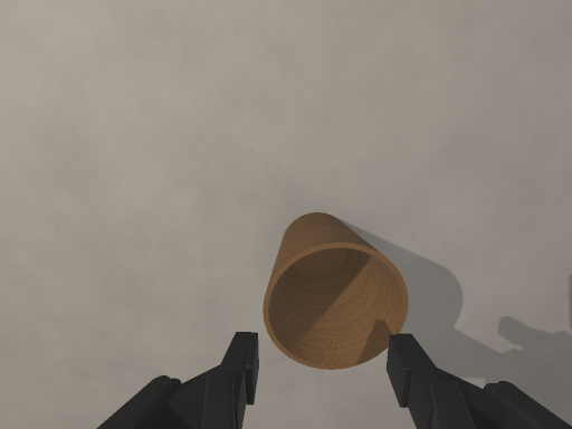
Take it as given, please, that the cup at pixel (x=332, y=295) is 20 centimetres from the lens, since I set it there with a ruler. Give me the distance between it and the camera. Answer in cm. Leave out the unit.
20

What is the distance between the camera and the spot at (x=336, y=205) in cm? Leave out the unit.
20.9

